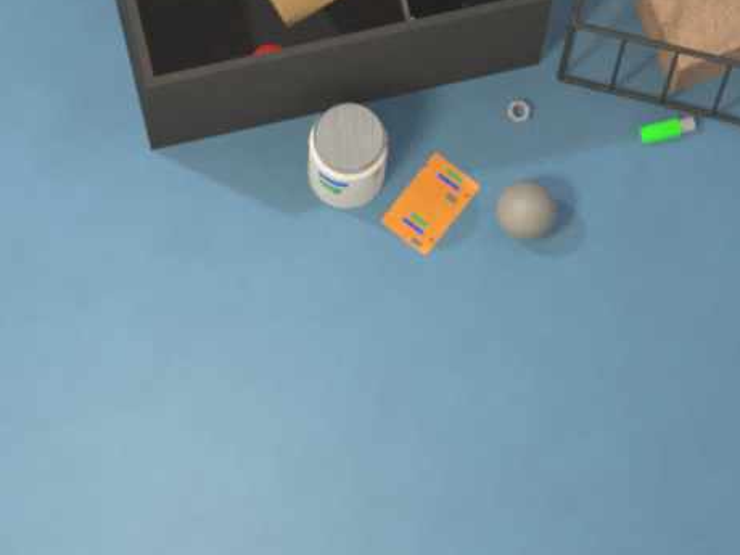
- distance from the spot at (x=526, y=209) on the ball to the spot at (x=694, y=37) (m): 0.23
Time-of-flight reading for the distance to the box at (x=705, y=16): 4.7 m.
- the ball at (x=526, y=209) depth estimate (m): 4.68
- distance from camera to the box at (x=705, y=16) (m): 4.7
